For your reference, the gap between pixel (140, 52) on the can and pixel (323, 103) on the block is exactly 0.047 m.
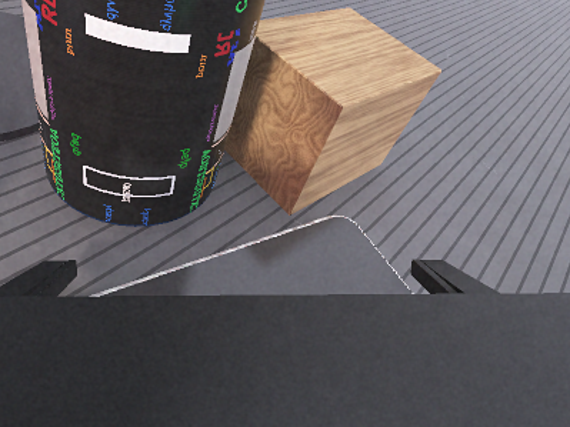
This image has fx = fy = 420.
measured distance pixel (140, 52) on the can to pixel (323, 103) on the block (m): 0.047
